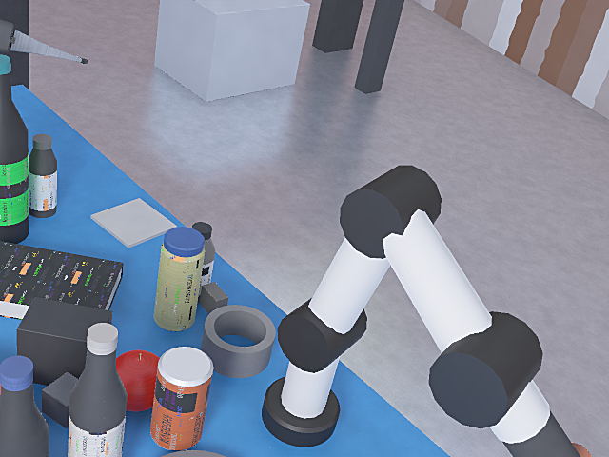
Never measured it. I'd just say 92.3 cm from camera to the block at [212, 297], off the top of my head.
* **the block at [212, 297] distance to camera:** 117 cm
